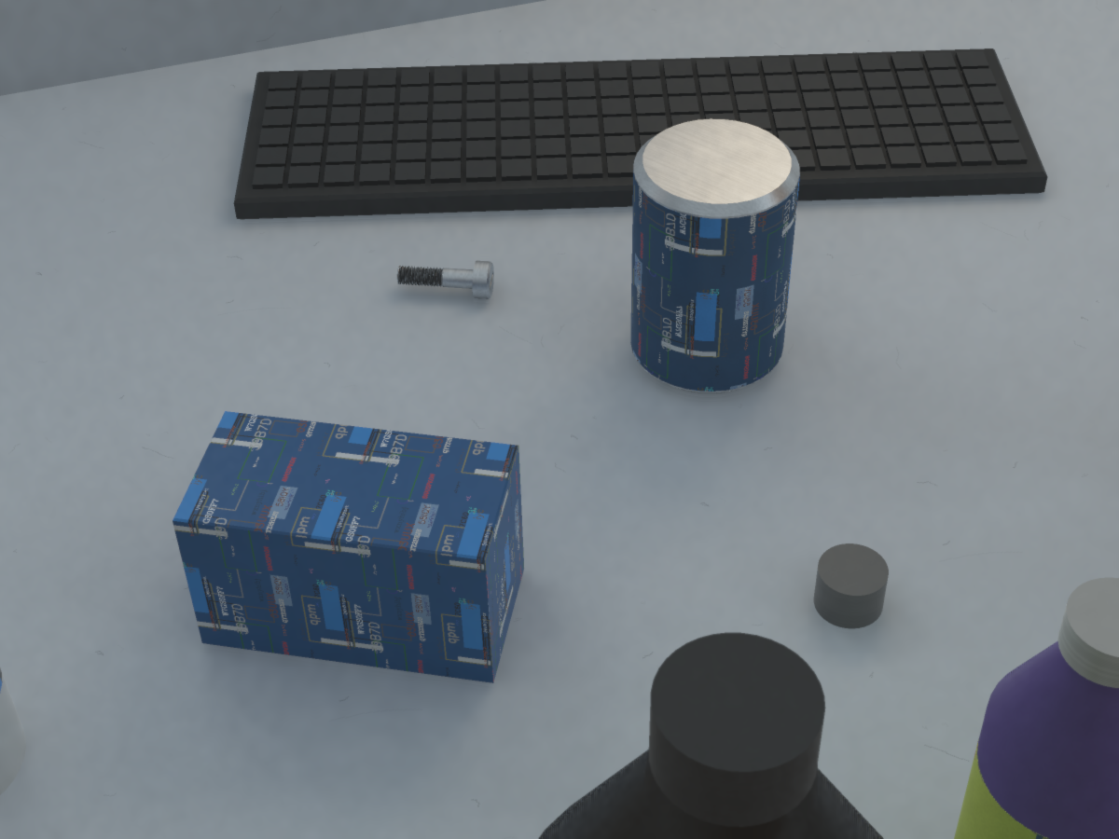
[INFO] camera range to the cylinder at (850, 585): 27.6 inches
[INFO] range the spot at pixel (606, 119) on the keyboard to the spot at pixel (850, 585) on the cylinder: 14.2 inches
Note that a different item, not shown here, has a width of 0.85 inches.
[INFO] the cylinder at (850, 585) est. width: 1.1 inches
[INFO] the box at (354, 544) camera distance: 25.6 inches
